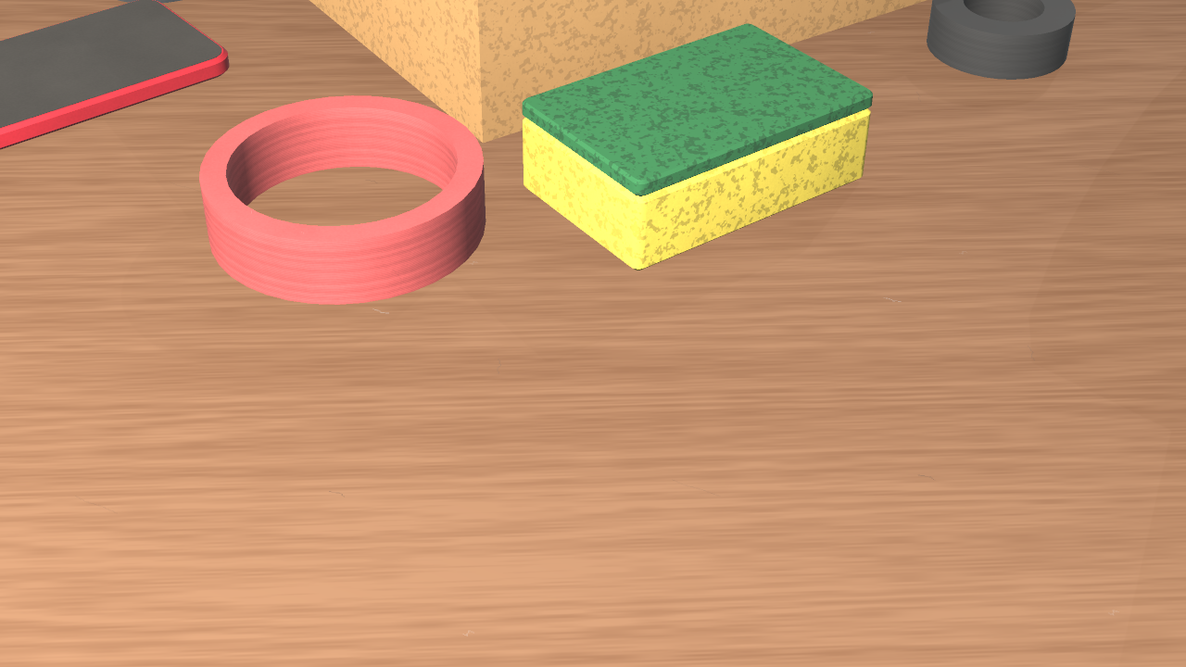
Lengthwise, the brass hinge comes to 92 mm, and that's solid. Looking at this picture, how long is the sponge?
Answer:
118 mm
